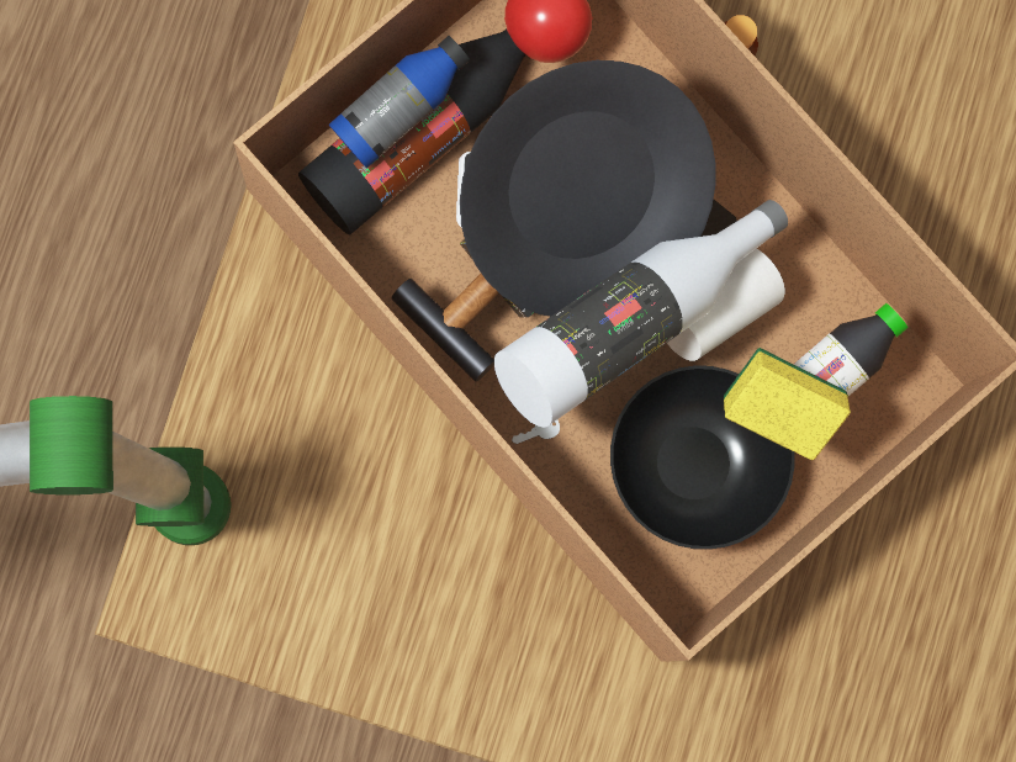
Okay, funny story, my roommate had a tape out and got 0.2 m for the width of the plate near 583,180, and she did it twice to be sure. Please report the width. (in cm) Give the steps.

True size ≈ 20.0 cm (as stated)
There's nothing to calculate: the width is 20.0 cm.
